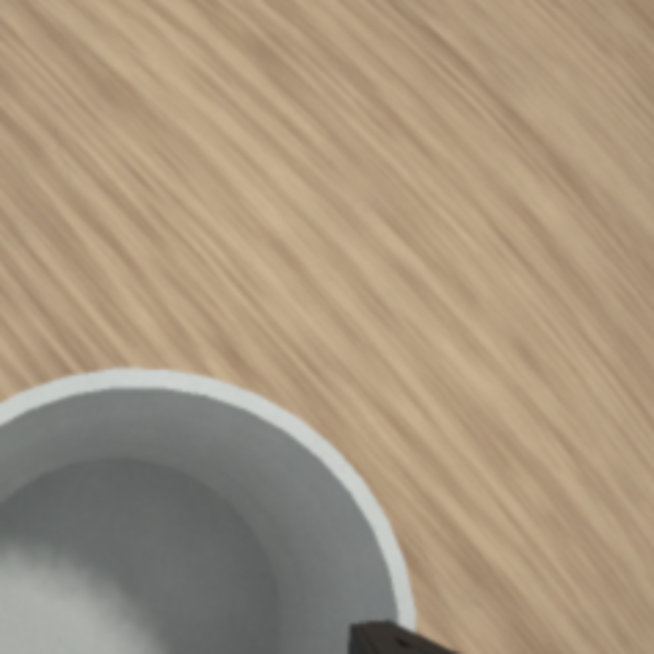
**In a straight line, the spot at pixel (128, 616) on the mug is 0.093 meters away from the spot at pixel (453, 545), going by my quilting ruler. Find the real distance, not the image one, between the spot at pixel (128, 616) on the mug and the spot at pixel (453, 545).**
0.093 meters

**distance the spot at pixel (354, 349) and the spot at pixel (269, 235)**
0.041 meters

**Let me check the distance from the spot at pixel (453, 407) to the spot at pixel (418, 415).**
0.013 meters

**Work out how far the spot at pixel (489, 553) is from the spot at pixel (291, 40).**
0.179 meters

